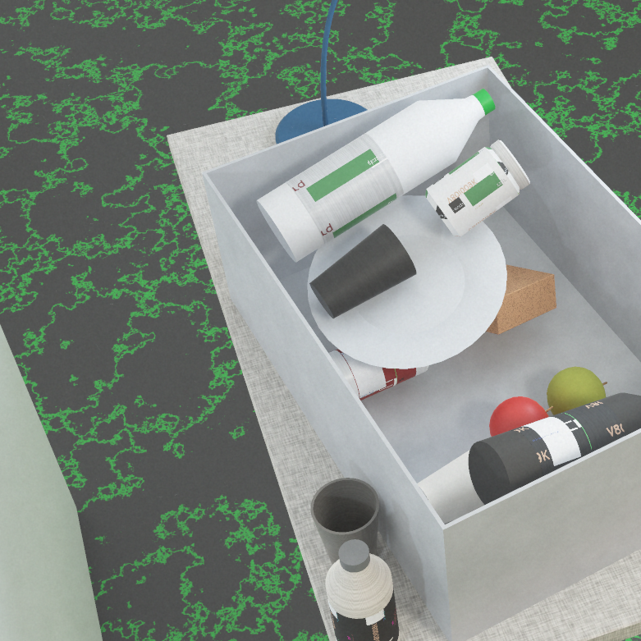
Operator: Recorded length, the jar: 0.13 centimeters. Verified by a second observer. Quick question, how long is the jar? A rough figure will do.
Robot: Roughly 11 centimeters. The 0.13 centimeters figure must have the wrong number or unit.
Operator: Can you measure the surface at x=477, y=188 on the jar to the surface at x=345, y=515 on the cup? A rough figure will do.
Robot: 41 centimeters
